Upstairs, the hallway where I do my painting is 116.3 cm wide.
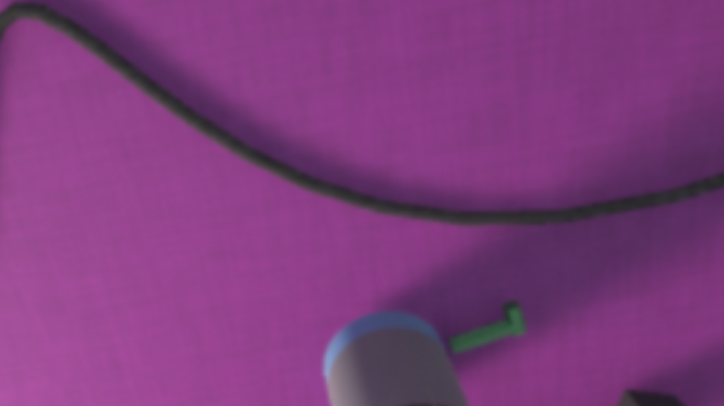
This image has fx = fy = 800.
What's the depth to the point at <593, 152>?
Depth: 38.6 cm.
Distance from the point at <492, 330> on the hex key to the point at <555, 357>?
They're about 4.4 cm apart.
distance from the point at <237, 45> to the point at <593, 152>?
Straight line: 16.6 cm.
